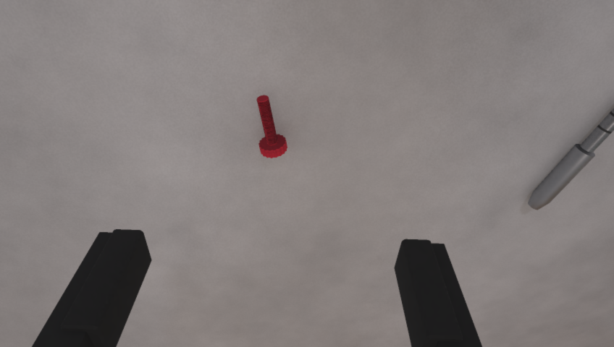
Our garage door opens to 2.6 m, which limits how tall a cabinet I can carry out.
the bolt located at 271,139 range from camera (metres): 0.165
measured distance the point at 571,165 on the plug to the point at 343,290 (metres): 0.152
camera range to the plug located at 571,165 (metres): 0.192
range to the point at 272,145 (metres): 0.166
